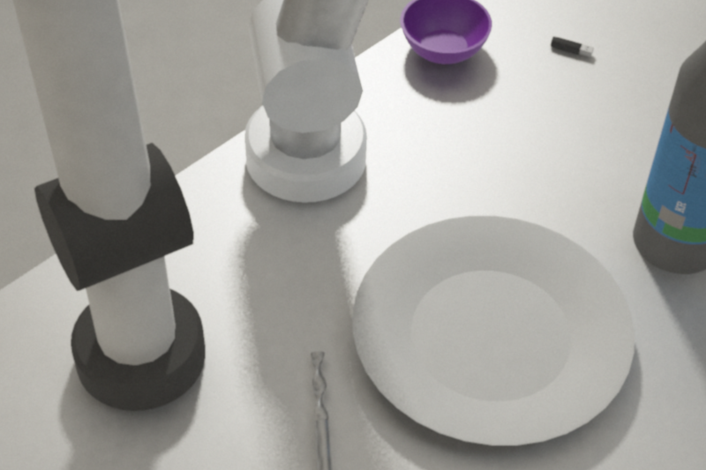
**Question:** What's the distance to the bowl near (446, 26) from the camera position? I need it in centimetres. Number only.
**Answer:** 127.9

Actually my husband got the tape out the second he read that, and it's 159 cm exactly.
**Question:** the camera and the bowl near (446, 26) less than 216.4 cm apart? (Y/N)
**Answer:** Y

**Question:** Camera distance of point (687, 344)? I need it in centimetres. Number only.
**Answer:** 130.5

